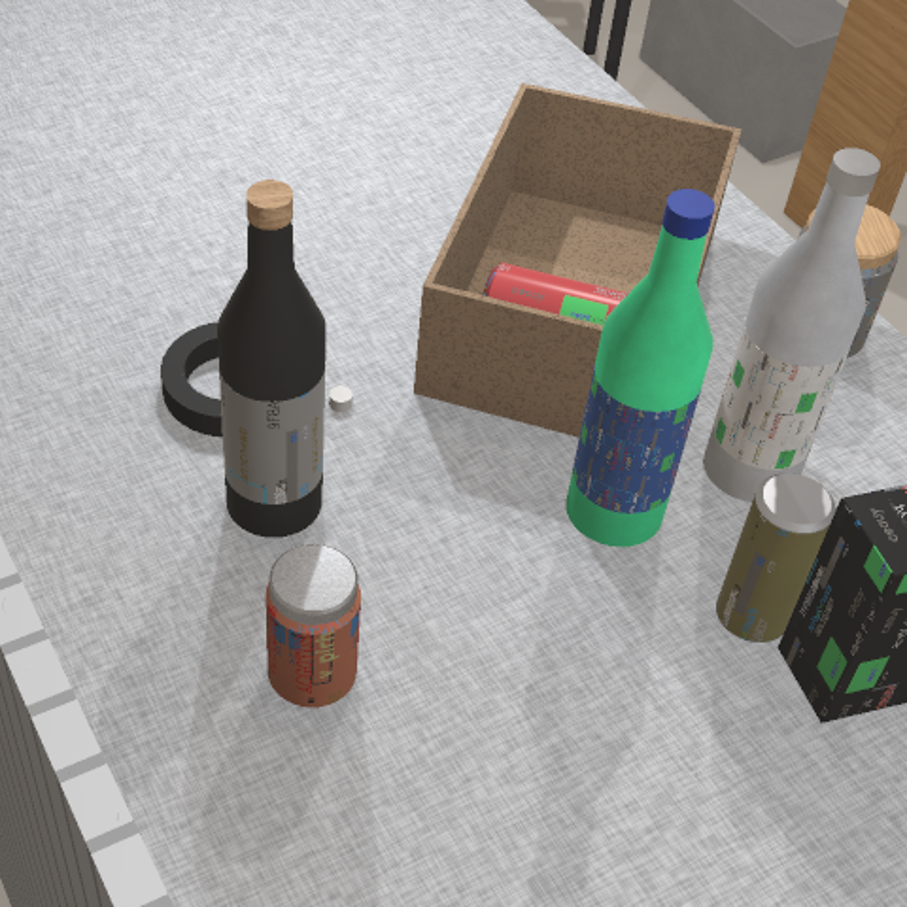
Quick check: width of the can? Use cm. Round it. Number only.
5
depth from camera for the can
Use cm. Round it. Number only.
100
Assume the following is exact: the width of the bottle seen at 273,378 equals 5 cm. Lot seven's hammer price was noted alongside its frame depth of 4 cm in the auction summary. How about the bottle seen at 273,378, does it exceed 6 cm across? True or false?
false
